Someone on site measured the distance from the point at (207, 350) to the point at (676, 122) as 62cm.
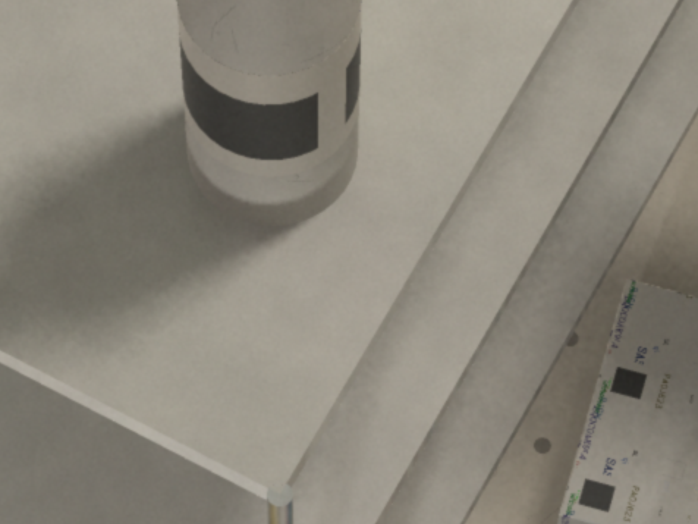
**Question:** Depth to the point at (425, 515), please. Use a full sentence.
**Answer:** Measured from the camera, the point at (425, 515) is 208cm away.

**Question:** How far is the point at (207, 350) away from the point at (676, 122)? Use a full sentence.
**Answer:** In the real scene, the point at (207, 350) and the point at (676, 122) are separated by 62cm, point to point.

